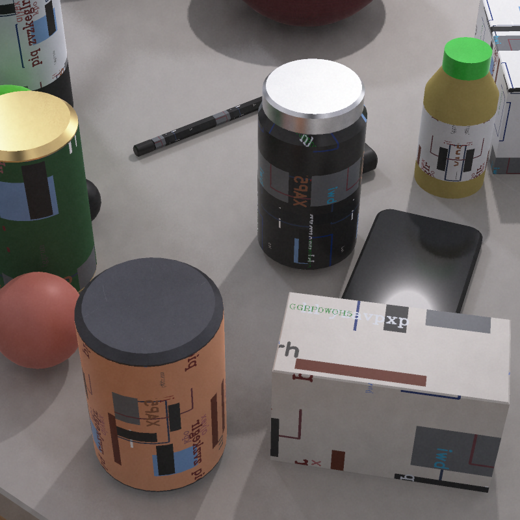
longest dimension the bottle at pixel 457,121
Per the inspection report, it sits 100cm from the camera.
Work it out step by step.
Depth = 100.0 cm (from the question)
Edges: (444, 197), (471, 38)
Size in the image = sqrt((471 - 444)**2 + (197 - 38)**2) = 161 px
Focal length ~ 1130 px
Real size = depth * size in the image / focal length = 100.0 * 161 / 1130 = 14.2 cm
